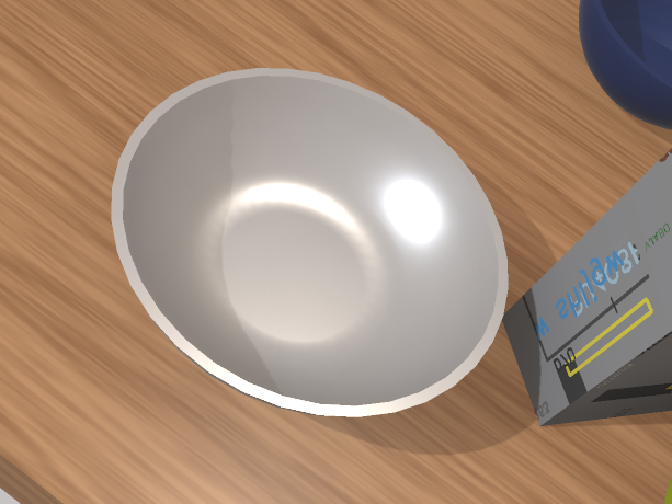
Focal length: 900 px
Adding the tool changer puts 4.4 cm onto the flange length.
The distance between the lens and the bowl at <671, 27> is 39.1 cm.
